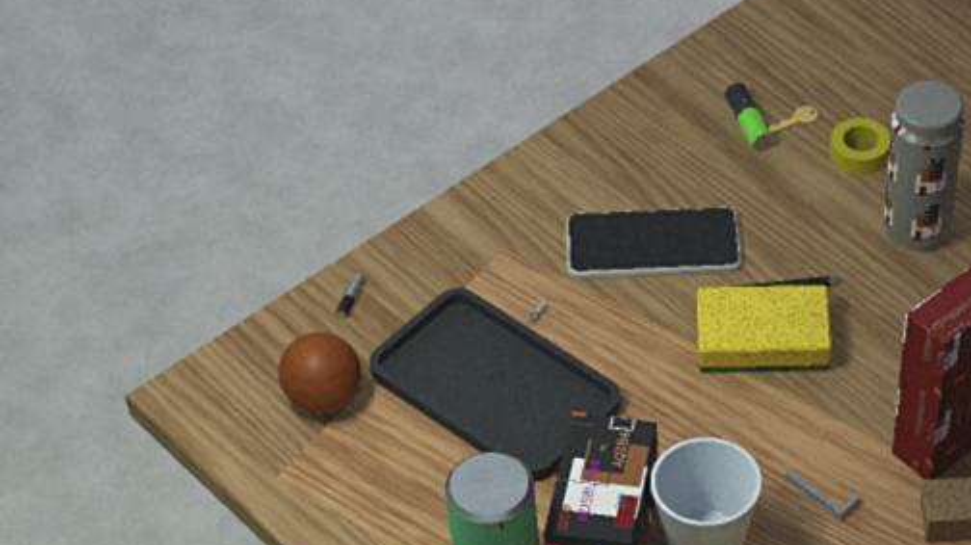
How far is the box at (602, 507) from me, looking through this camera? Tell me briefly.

The range from the camera to the box at (602, 507) is 1.87 meters.

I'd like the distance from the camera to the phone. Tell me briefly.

The range from the camera to the phone is 2.13 meters.

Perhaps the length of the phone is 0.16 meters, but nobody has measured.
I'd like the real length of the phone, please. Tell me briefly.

The span of the phone along its longest direction is 0.15 meters.

